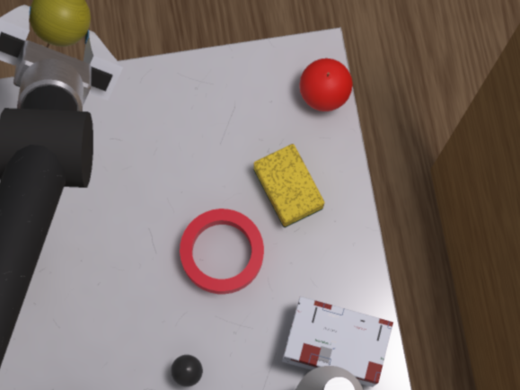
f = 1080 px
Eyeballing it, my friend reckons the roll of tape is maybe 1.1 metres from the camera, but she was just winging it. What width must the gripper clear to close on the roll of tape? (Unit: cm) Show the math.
Depth ≈ 136.8 cm
Edge pixels: (180, 251), (263, 251)
Size in the image = 263 − 180 = 83 px
True size = depth × size in the image / focal length = 136.8 × 83 / 1080 = 10.5 cm
